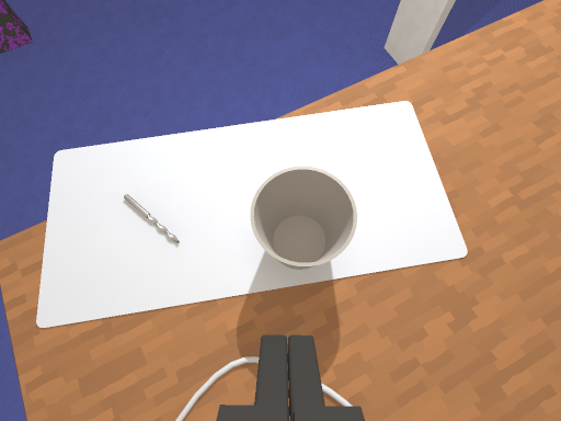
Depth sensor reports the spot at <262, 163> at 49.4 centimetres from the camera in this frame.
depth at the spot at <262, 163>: 49.4 centimetres
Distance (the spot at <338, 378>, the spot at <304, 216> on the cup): 21.3 centimetres
